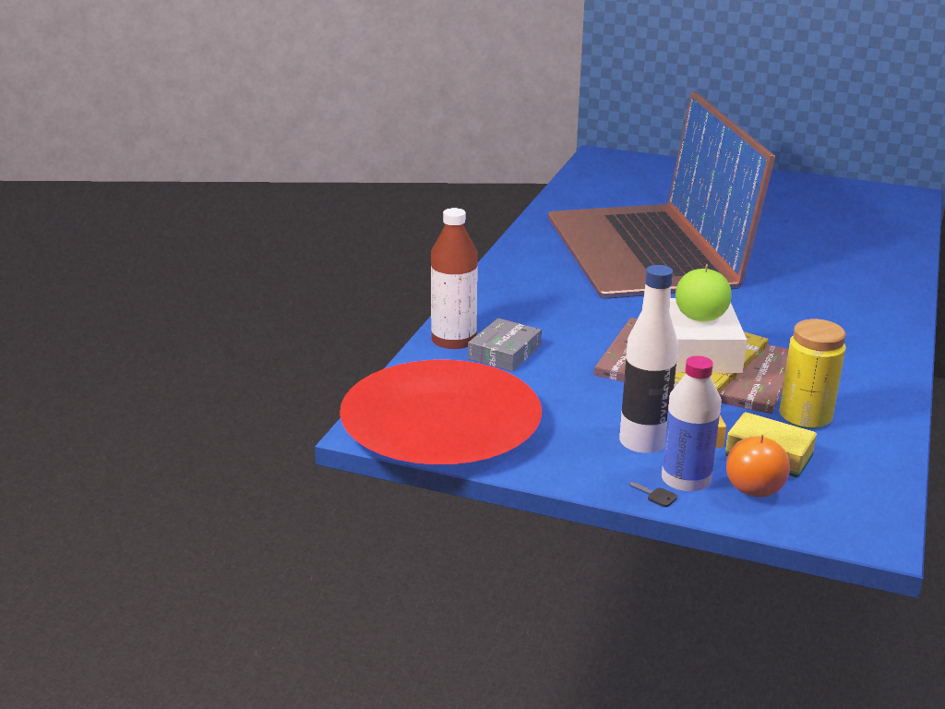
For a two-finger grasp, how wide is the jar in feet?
0.2 feet
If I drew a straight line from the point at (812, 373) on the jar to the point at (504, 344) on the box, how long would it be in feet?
1.4 feet
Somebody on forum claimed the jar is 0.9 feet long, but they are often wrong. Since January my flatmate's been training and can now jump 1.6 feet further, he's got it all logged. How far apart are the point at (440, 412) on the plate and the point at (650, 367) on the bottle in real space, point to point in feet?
0.9 feet
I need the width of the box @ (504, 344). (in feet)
0.3 feet
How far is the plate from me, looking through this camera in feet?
5 feet
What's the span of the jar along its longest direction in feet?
0.5 feet
